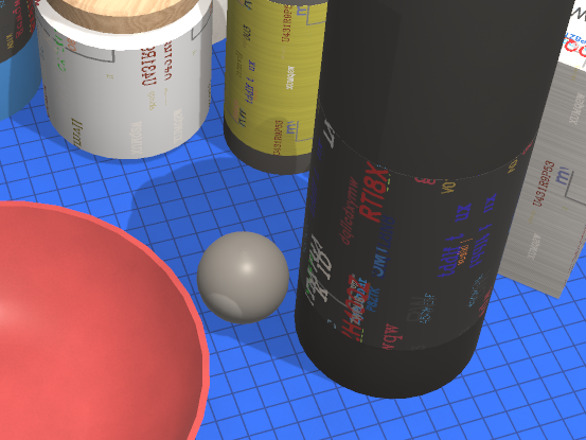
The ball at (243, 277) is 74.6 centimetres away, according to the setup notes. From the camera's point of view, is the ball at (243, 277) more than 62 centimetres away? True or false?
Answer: True.
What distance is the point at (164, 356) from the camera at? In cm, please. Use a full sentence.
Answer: The point at (164, 356) is at a depth of 73.5 centimetres.
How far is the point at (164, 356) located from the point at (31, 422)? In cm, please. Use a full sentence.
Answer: The segment joining the point at (164, 356) and the point at (31, 422) has a length of 7.4 centimetres.
